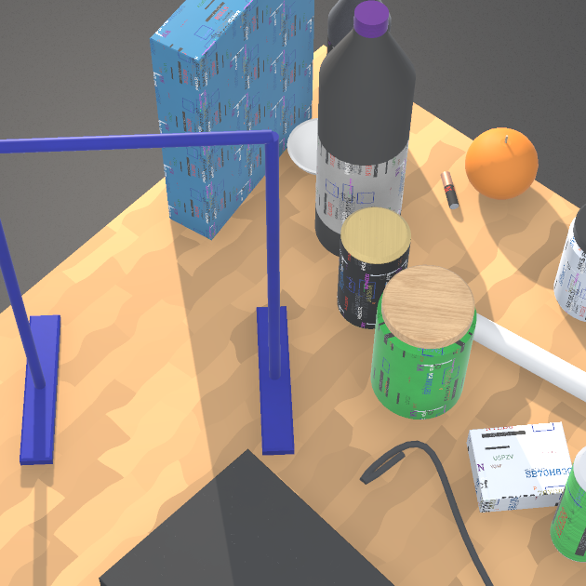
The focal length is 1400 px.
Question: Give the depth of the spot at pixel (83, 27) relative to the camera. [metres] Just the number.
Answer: 2.79

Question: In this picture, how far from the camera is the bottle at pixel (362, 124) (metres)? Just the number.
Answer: 1.26

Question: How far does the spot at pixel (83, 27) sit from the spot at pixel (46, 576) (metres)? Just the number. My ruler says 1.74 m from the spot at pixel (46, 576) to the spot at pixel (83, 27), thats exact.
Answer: 1.74

